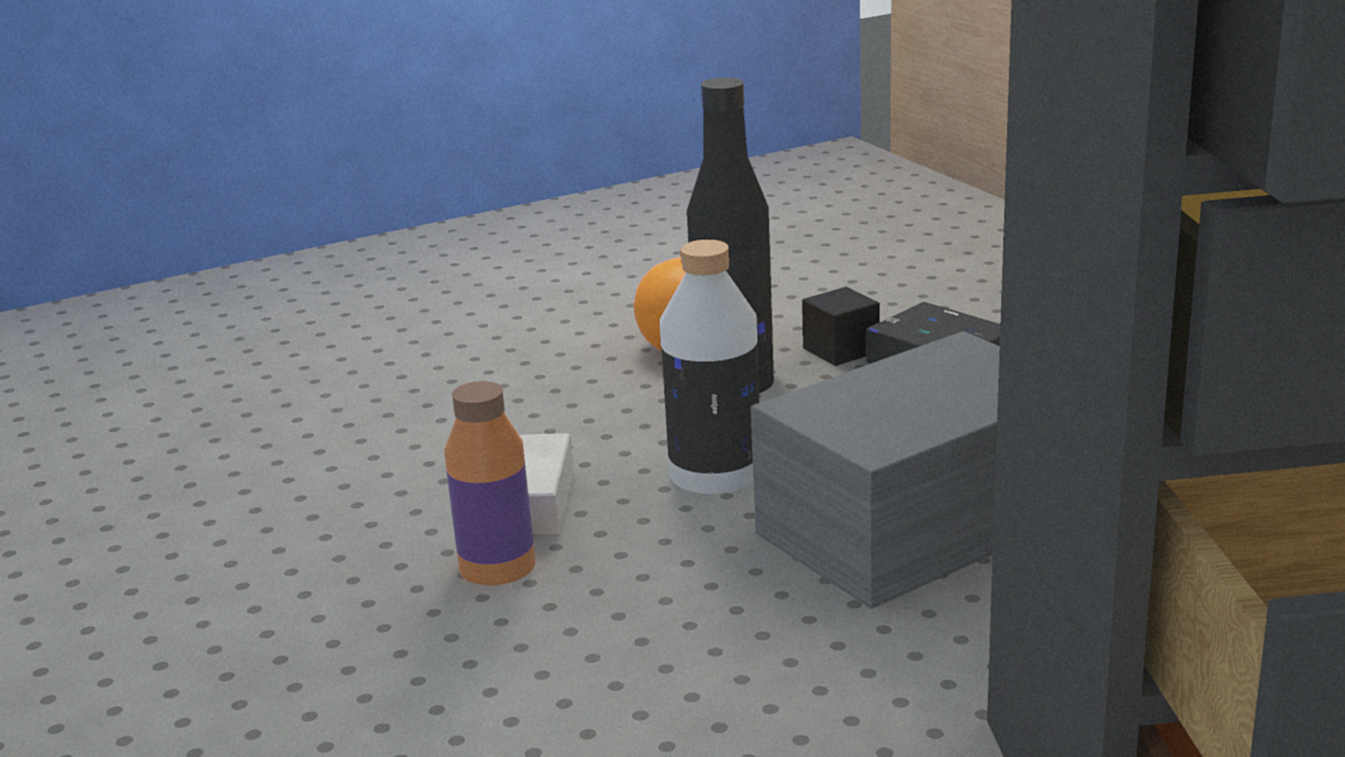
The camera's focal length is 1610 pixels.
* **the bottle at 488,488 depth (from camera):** 37 inches
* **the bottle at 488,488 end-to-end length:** 5 inches
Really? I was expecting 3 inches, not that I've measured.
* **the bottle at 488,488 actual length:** 5 inches
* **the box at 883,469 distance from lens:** 35 inches
